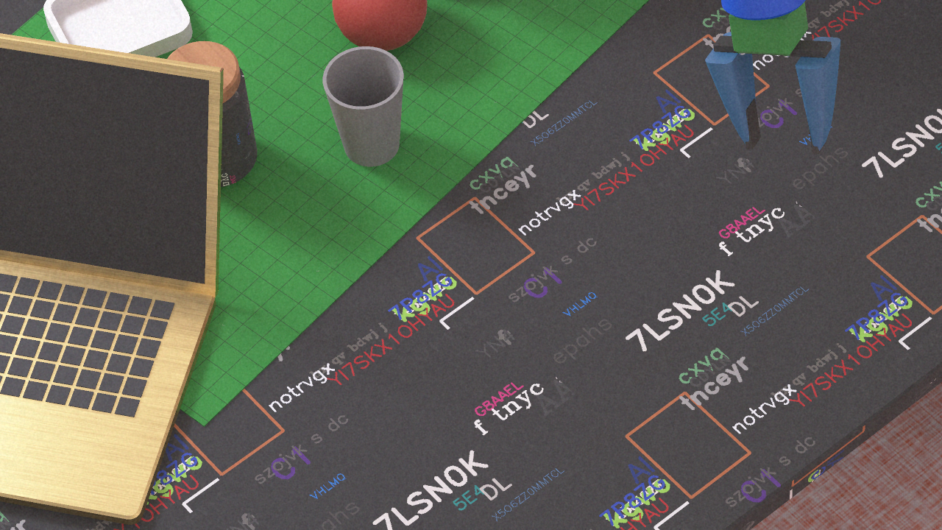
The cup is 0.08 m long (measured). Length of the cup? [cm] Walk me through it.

True size ≈ 8.0 cm (your figure)
There's nothing to calculate: the length is 8.0 cm.
